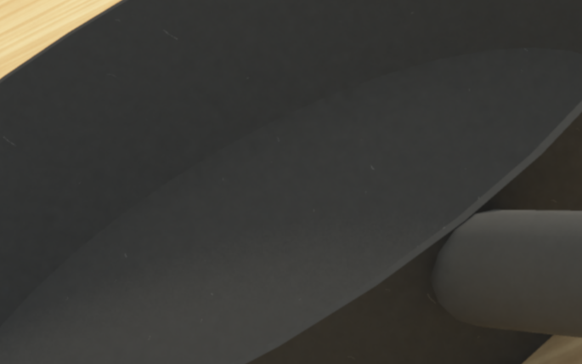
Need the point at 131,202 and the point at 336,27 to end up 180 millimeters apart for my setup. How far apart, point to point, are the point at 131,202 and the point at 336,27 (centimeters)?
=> approximately 7.1cm
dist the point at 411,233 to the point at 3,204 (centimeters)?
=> approximately 13.6cm
